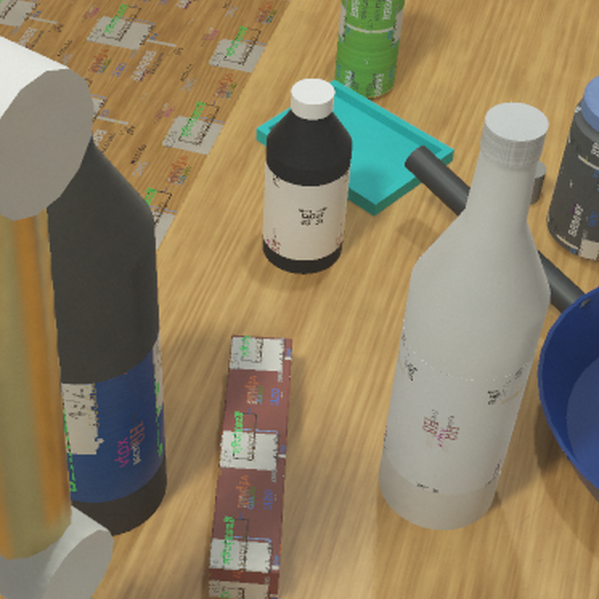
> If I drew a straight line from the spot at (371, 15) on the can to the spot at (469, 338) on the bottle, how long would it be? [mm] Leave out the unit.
454
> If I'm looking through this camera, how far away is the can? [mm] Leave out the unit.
1042
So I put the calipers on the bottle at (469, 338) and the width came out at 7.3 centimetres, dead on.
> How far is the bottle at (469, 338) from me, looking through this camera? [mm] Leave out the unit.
671
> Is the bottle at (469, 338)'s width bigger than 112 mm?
No
